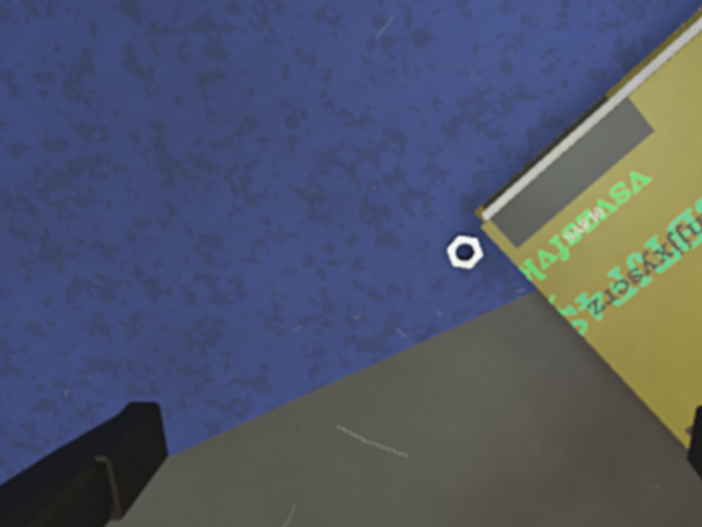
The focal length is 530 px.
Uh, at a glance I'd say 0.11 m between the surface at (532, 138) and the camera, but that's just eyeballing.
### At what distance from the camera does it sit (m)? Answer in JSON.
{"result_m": 0.154}

